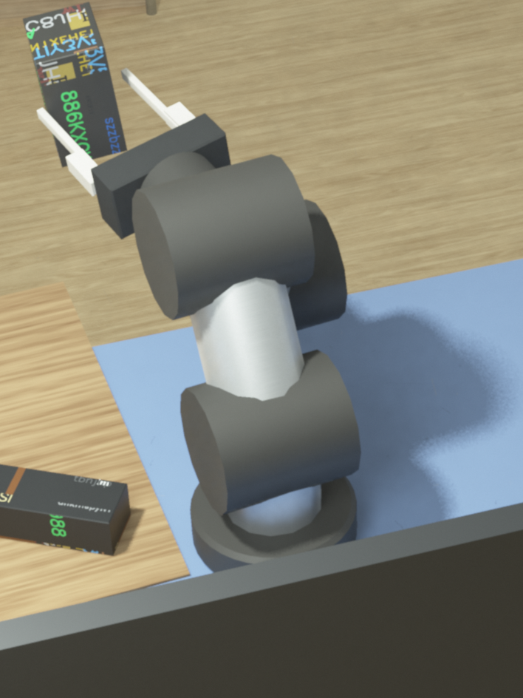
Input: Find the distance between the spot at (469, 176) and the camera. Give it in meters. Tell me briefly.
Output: Looks like 3.1 m.
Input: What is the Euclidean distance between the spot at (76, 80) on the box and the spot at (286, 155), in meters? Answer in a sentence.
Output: I'd say 1.34 m.
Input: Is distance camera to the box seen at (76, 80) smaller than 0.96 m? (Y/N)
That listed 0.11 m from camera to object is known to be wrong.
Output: N
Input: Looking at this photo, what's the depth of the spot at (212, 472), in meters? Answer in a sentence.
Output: I'd estimate 1.57 m.
